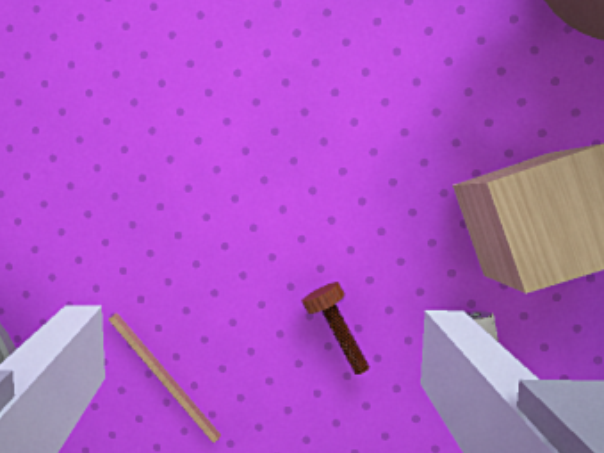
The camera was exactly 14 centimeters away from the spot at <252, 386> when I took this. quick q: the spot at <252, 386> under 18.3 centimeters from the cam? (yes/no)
Yes.
